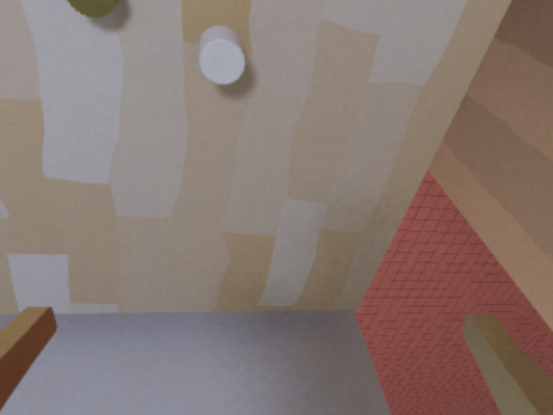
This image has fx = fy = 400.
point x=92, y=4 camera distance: 8.4 in
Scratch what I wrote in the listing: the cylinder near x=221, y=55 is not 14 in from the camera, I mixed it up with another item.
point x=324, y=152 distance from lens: 12.4 in
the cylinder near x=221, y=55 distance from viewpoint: 8.9 in
